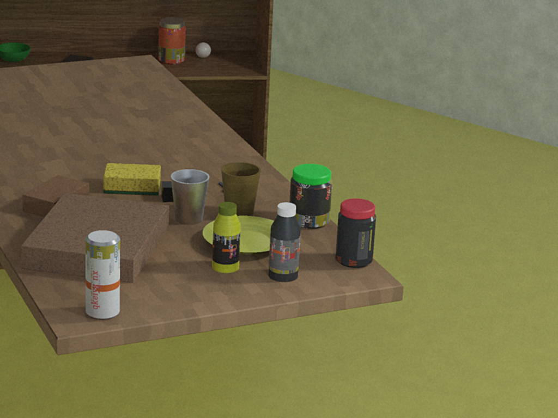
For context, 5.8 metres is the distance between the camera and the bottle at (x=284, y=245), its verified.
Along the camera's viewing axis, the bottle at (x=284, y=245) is 5.8 metres out.
